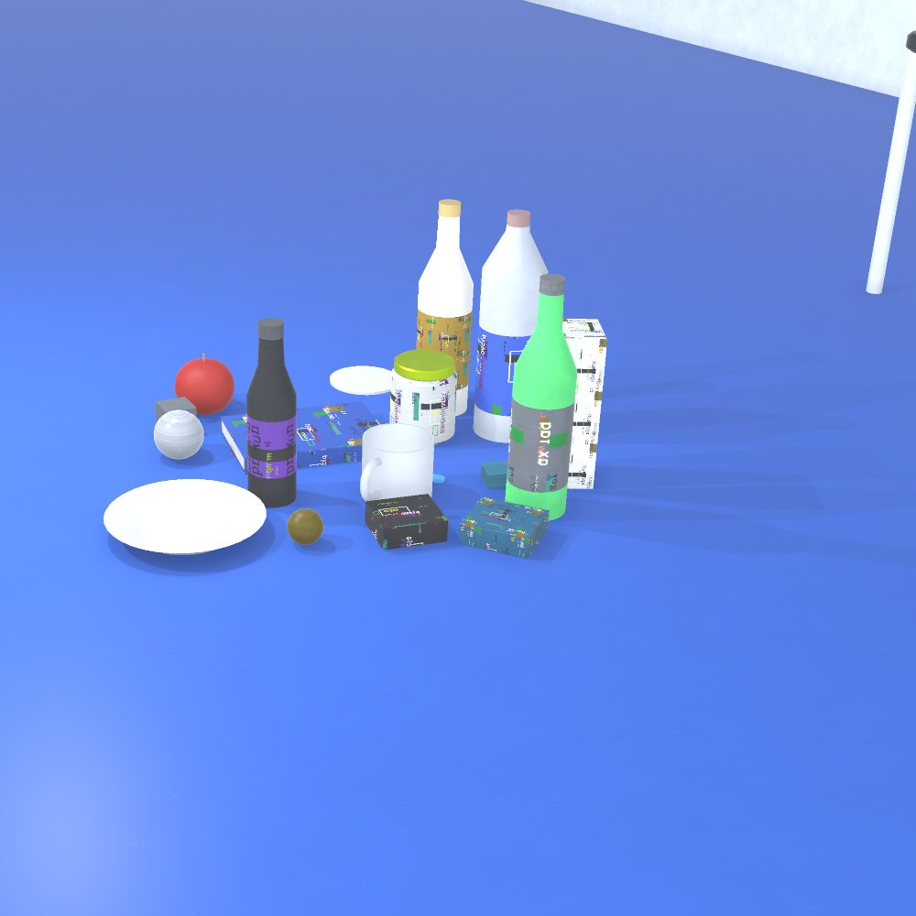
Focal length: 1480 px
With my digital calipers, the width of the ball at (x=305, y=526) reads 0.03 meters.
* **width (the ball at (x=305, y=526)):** 0.03 meters.
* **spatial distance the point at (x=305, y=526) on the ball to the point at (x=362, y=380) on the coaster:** 0.38 meters.
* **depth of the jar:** 1.42 meters.
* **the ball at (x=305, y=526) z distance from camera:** 1.24 meters.
